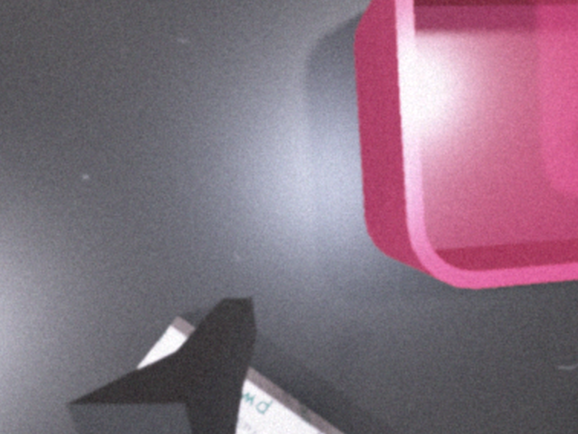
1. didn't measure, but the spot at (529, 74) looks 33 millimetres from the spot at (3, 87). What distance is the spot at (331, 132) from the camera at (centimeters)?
29.1cm.
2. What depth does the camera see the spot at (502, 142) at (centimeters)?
29.3cm.
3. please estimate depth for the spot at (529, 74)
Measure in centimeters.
29.2cm.
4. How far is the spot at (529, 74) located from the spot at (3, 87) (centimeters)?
26.2cm.
